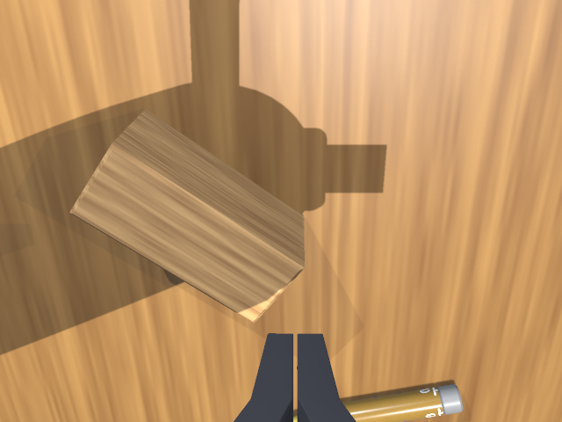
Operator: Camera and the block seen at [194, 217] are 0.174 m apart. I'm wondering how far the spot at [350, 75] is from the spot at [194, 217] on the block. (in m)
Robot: 0.078 m
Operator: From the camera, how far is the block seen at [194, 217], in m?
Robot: 0.174 m
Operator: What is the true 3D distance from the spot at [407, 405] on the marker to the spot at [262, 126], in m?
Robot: 0.152 m
